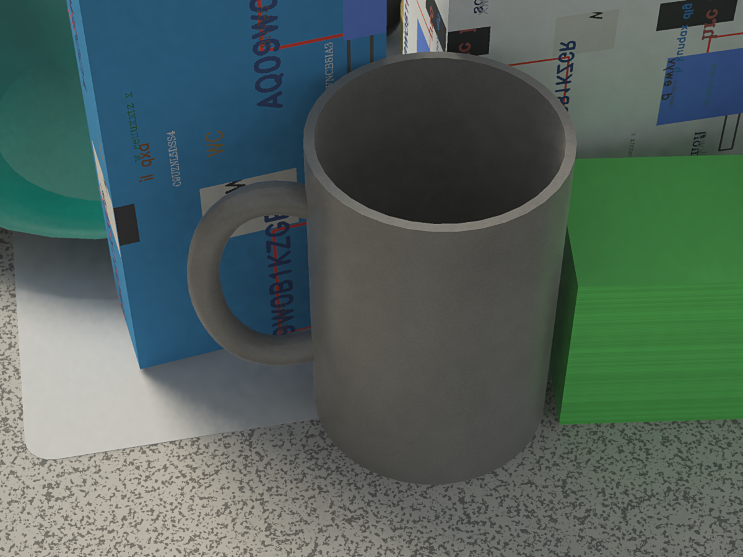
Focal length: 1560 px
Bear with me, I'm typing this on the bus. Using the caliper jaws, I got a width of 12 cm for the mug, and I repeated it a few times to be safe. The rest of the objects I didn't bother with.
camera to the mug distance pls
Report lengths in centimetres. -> 47.7 cm
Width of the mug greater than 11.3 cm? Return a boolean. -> true
